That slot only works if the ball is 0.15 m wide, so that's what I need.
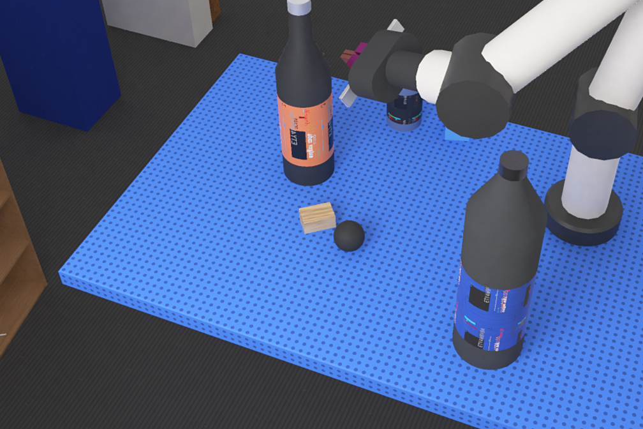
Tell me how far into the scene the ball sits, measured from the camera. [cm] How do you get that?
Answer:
Real size ≈ 4.1 cm
Edge pixels: (333, 236), (364, 236)
Size in the image = 364 - 333 = 31 px
Focal length ≈ 930 px
Depth = focal length · real size / size in the image = 930 · 4.1 / 31 = 123.0 cm
